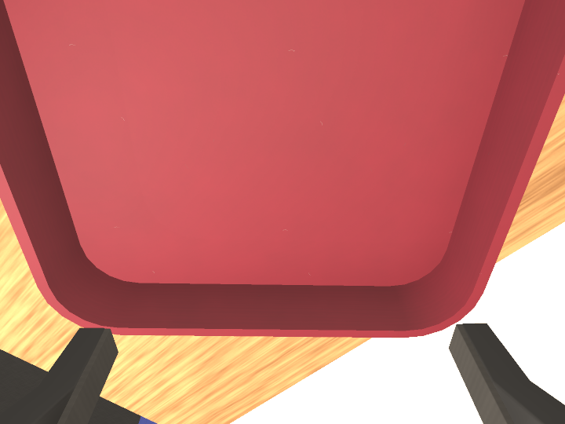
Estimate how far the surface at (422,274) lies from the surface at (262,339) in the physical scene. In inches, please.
approximately 5.6 inches
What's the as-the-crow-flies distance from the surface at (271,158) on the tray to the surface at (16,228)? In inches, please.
approximately 5.8 inches
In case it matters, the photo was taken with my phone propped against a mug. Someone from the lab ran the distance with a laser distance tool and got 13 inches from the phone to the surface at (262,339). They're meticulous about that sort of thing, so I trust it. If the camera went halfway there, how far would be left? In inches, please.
6.5 inches
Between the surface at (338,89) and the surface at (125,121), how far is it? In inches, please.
approximately 4.9 inches
